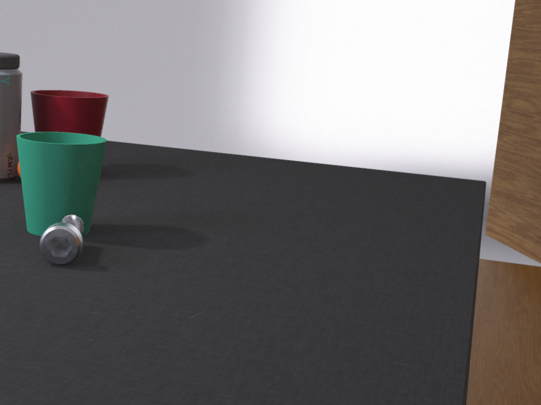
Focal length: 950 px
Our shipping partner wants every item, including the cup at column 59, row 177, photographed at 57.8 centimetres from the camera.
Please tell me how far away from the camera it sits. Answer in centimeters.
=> roughly 77.9 centimetres
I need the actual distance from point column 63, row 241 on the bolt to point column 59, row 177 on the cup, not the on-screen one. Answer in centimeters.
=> roughly 8.5 centimetres
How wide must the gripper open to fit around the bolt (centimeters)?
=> roughly 3.1 centimetres
